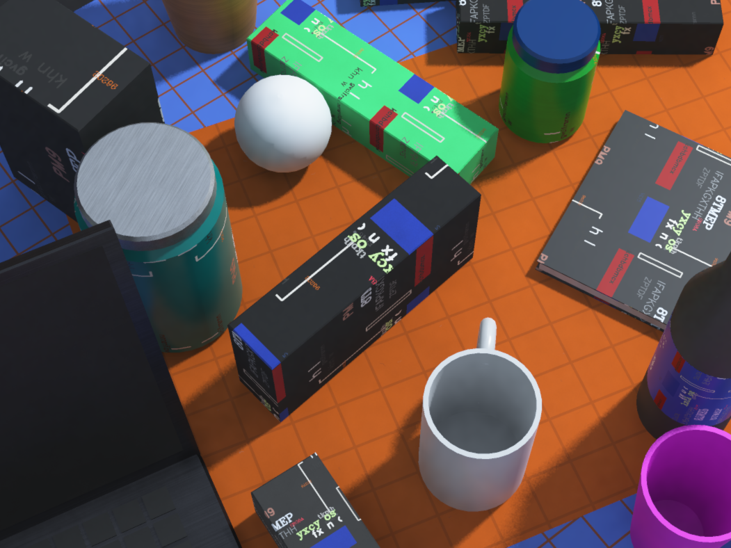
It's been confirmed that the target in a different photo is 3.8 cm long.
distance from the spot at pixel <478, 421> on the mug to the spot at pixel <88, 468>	24.3 cm
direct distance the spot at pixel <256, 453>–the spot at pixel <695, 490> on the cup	27.3 cm
